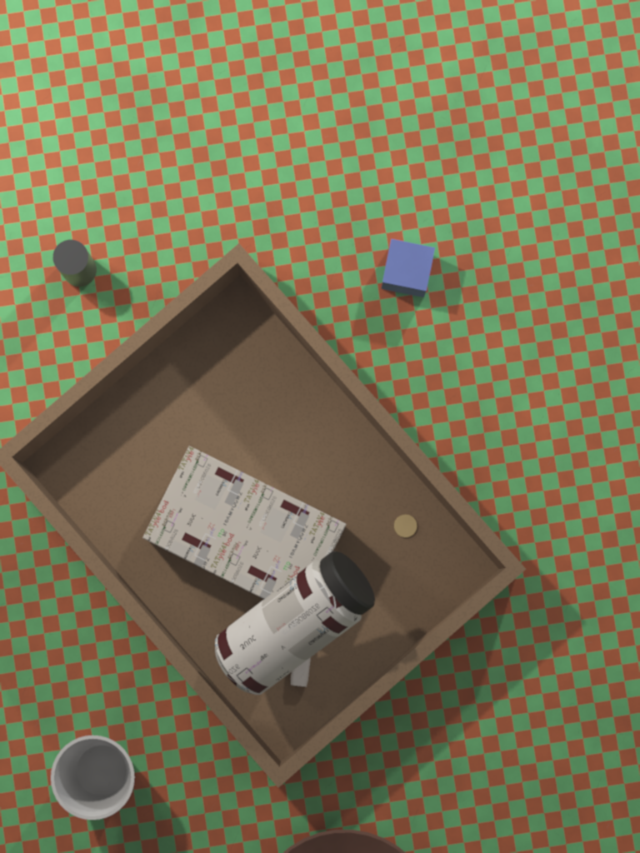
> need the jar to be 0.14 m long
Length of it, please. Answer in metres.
0.15 m
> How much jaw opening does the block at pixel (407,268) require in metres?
0.04 m
